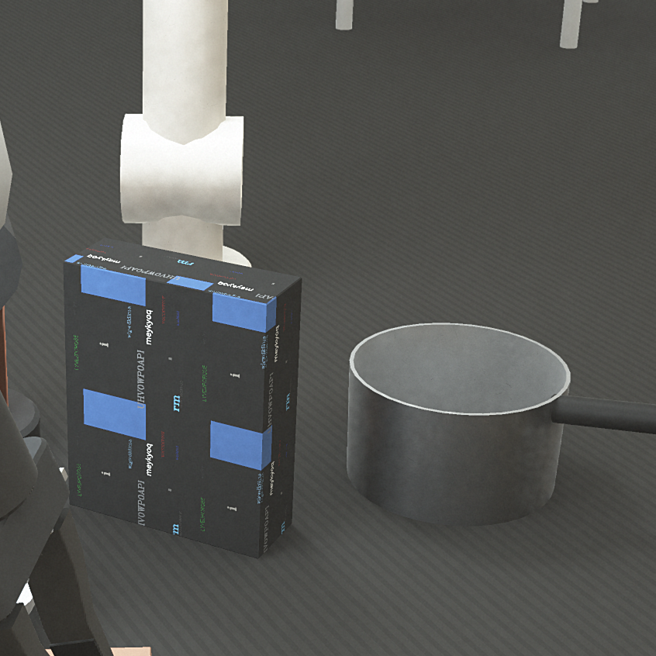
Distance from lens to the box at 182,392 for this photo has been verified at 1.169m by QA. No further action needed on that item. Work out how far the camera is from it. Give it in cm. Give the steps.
Depth = 116.9 cm (as stated)
No estimate is needed, so the answer is 116.9 cm.
